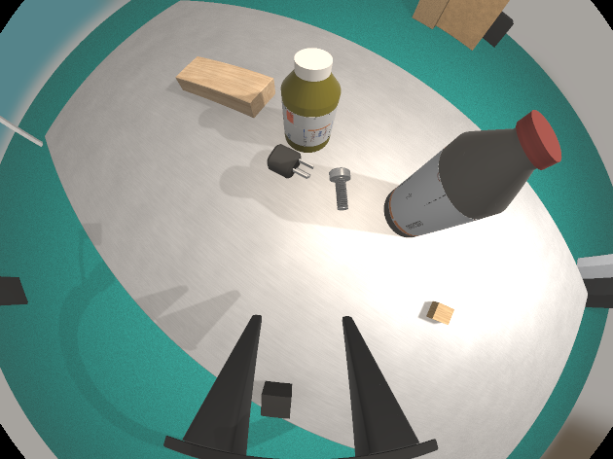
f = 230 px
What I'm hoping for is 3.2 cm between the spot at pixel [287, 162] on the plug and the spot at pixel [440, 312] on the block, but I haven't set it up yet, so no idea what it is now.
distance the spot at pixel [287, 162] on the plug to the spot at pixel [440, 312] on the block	23.3 cm
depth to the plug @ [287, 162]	21.9 cm
